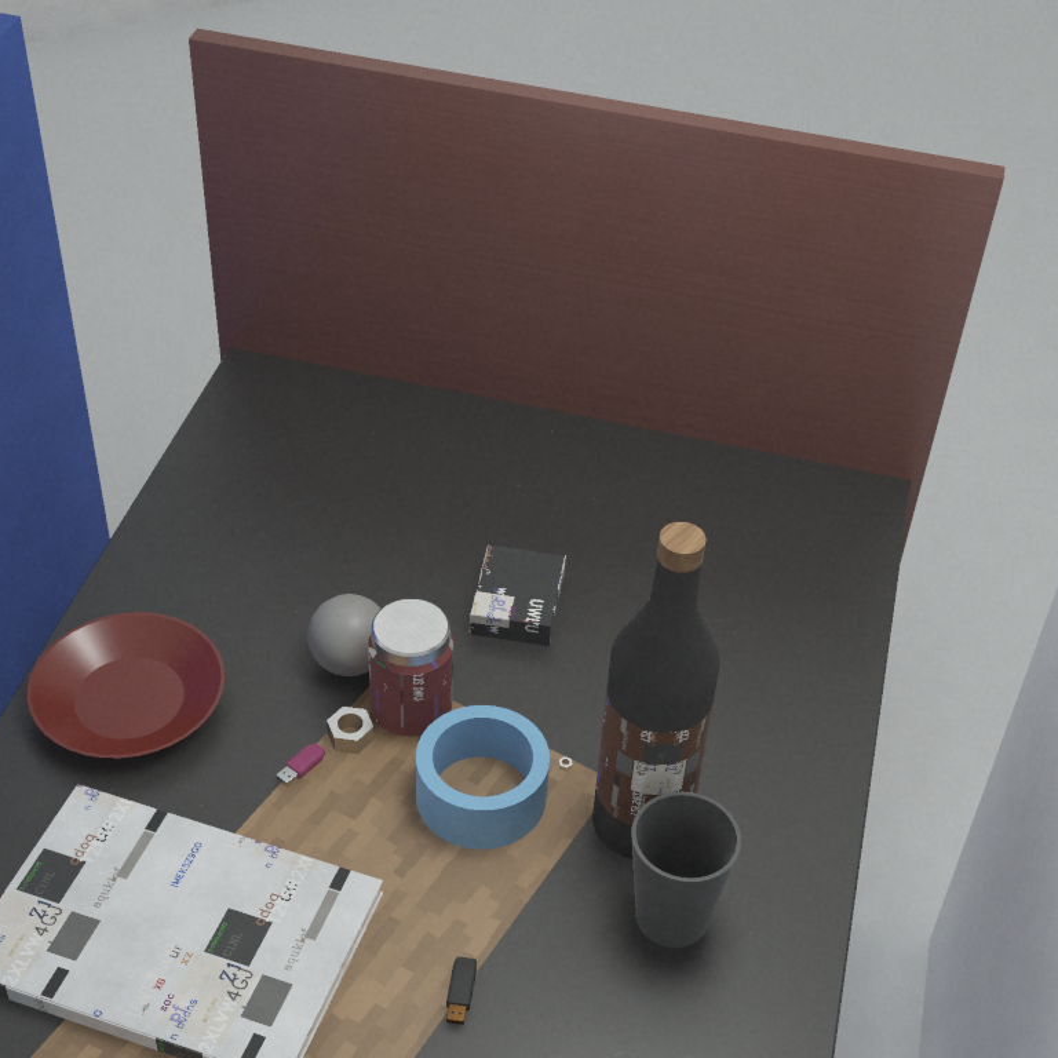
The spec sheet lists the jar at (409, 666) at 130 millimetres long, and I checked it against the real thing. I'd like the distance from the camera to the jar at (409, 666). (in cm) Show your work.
Actual span ~ 13.0 cm (as stated)
Edge pixels: (410, 599), (410, 734)
Apparent span = 734 - 599 = 135 px
Focal length ~ 1740 px
Distance from the camera = focal length * actual span / apparent span = 1740 * 13.0 / 135 = 167.6 cm
